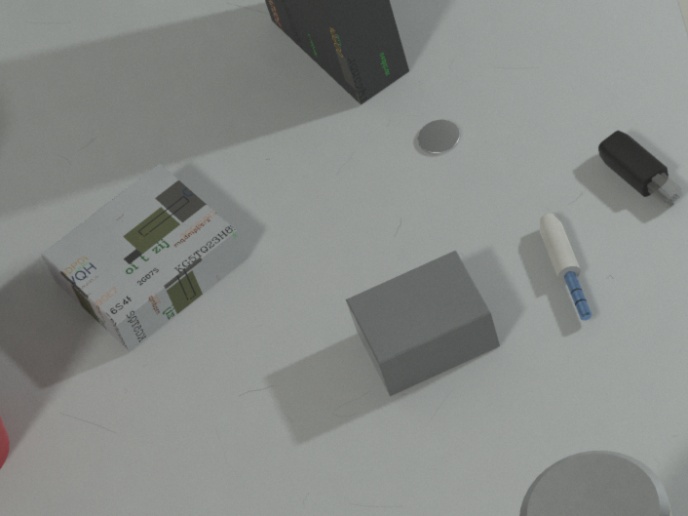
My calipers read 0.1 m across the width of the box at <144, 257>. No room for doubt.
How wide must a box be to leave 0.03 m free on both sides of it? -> That would be 0.16 m.
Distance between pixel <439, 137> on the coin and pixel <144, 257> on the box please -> It comes to 0.21 m.
